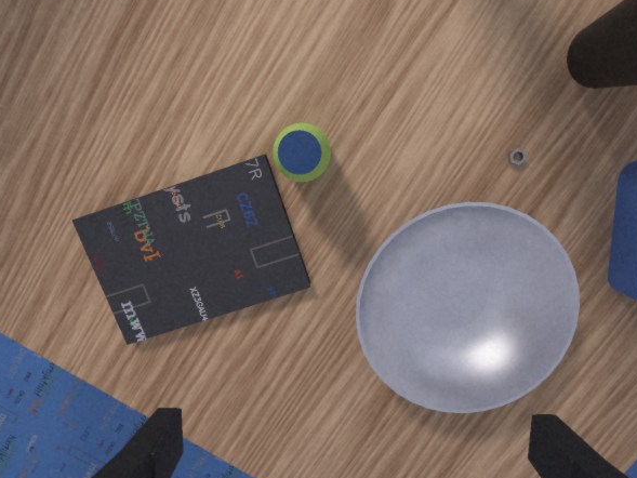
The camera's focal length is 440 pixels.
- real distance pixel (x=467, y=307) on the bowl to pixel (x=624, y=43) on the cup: 0.237 m.
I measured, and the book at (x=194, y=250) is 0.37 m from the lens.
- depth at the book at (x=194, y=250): 0.37 m.
